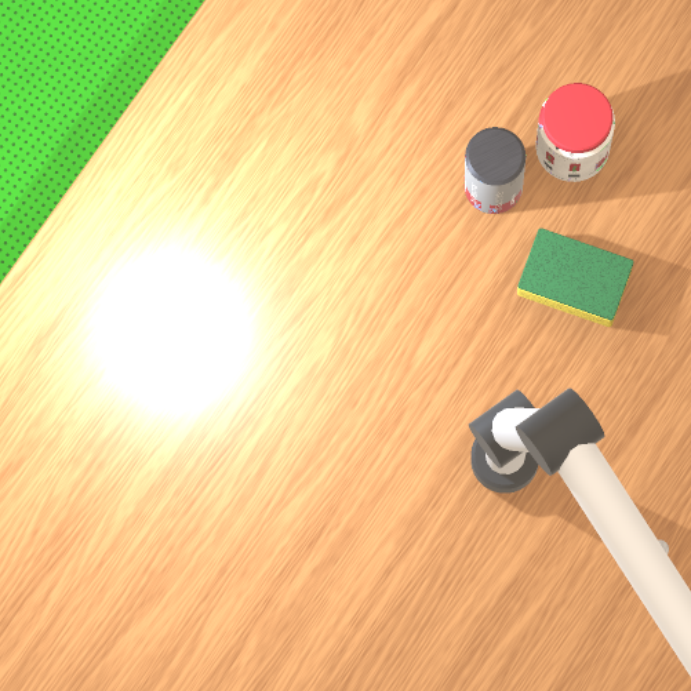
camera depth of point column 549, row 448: 2.45 m
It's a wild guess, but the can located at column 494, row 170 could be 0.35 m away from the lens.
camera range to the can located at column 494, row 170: 2.88 m
